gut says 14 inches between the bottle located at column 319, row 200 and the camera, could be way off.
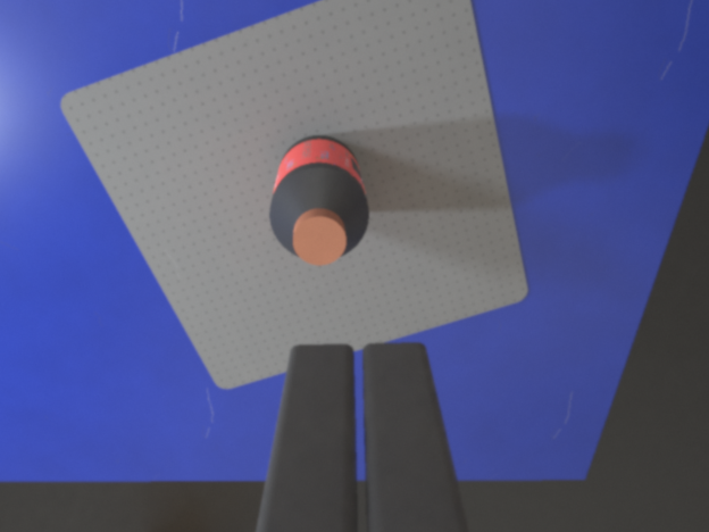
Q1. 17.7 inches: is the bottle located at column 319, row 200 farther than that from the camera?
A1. Nope

